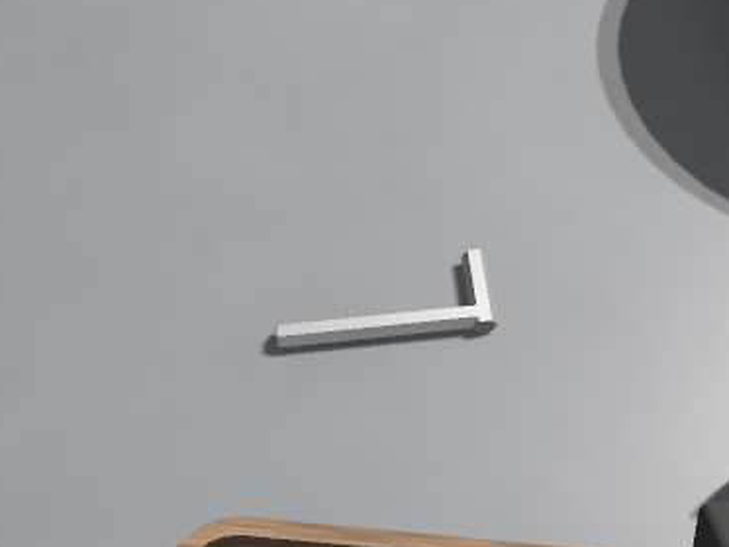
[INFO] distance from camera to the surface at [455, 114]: 0.414 meters
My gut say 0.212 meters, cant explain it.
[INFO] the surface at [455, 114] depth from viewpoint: 0.414 meters
